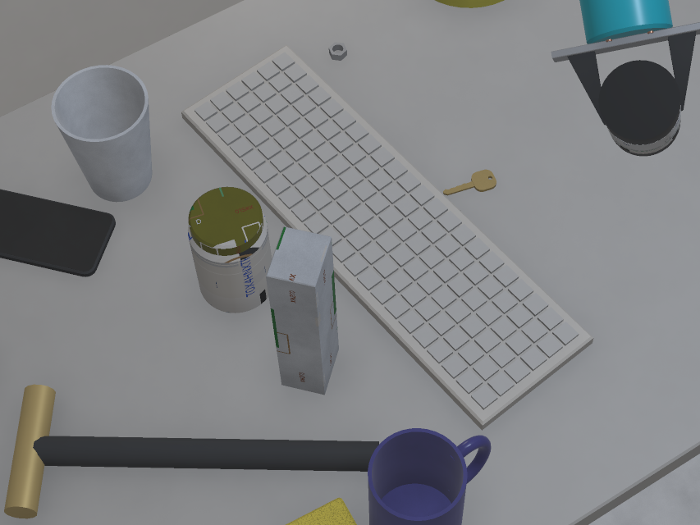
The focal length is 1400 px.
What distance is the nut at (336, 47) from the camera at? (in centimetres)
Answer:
Roughly 140.6 centimetres.
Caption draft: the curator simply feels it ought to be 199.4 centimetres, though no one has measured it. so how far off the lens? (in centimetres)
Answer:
Roughly 140.6 centimetres.
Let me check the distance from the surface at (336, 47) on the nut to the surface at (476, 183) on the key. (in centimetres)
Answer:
Roughly 21.3 centimetres.
